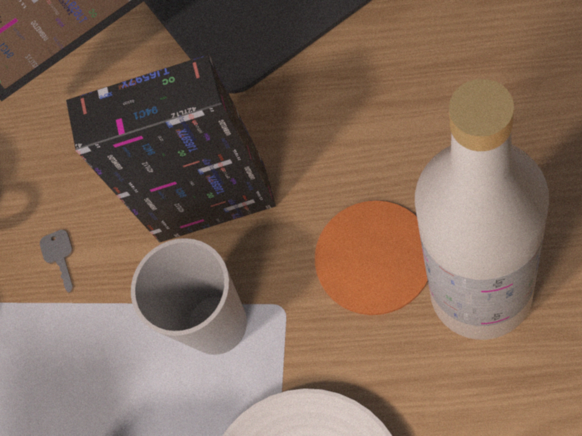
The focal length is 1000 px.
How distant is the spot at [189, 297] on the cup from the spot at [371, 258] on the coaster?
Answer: 0.142 m
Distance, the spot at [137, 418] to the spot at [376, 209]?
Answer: 0.241 m
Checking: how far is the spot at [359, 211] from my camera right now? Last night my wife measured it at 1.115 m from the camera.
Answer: 1.115 m
